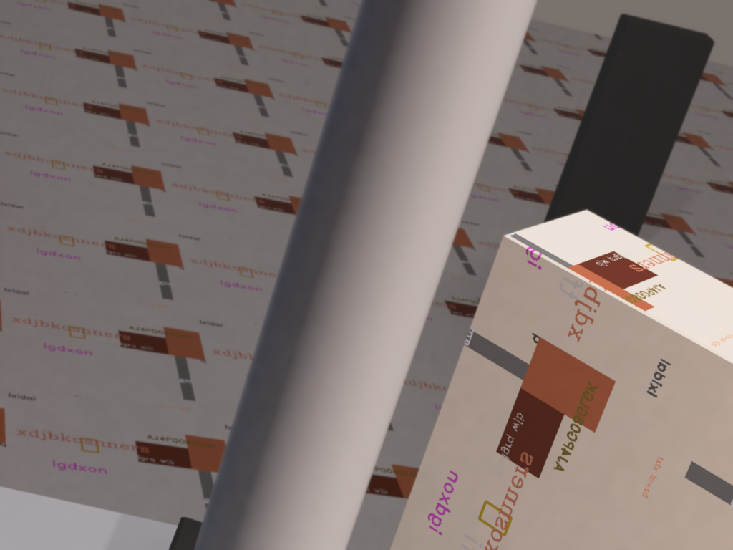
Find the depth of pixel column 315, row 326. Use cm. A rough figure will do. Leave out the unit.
19
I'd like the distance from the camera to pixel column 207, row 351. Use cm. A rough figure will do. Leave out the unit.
272
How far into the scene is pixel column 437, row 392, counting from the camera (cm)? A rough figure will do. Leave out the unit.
283
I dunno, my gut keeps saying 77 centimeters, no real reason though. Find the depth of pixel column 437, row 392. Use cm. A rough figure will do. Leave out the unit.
283
